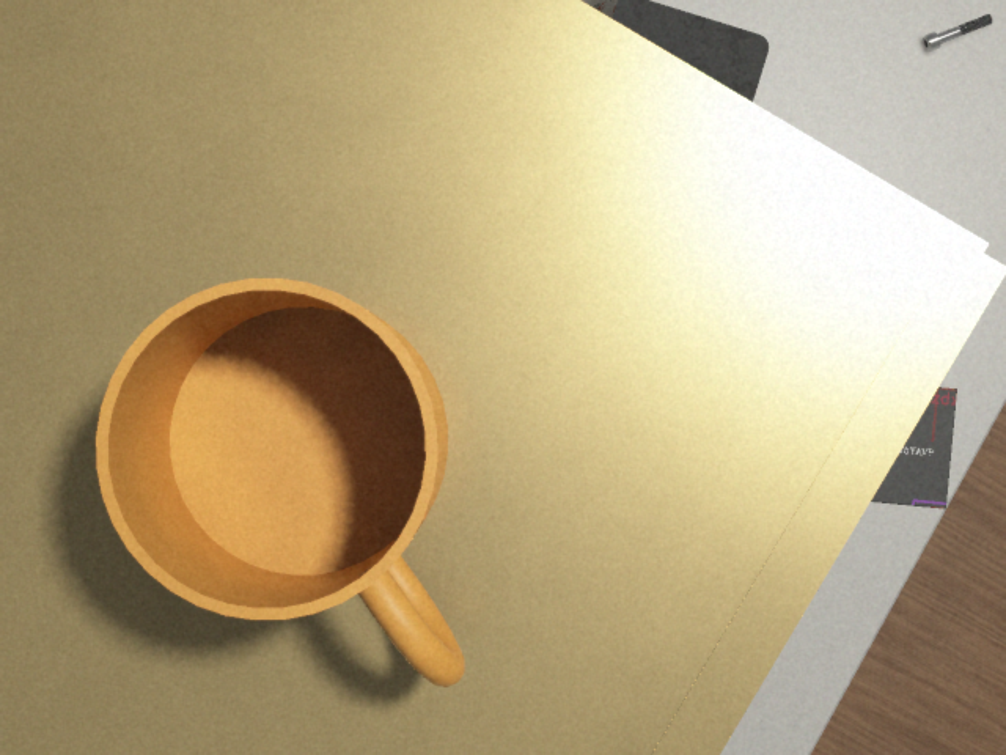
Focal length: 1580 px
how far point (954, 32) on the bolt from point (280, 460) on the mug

31.7 inches

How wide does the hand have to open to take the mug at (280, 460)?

3.4 inches

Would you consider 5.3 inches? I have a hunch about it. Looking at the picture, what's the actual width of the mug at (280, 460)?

3.4 inches

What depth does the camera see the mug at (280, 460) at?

18.5 inches

